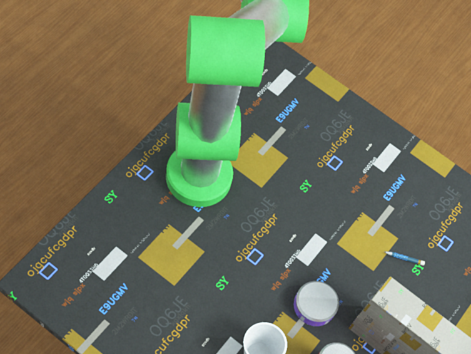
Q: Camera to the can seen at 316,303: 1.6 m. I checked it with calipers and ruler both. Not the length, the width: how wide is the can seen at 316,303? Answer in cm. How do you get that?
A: Depth ≈ 160.0 cm (as stated)
Edge pixels: (298, 290), (333, 316)
Apparent span = √((333 - 298)² + (316 - 290)²) = 44 px
Focal length ≈ 820 px
Actual span = depth × apparent span / focal length = 160.0 × 44 / 820 = 8.6 cm
